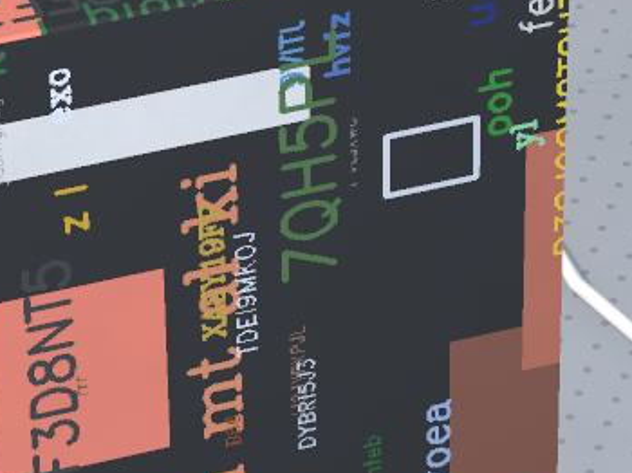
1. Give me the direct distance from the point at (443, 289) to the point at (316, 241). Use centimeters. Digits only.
3.4
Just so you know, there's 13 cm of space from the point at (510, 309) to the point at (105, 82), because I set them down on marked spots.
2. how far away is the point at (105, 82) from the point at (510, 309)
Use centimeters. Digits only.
13
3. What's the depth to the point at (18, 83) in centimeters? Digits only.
108.5
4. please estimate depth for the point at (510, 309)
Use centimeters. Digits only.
117
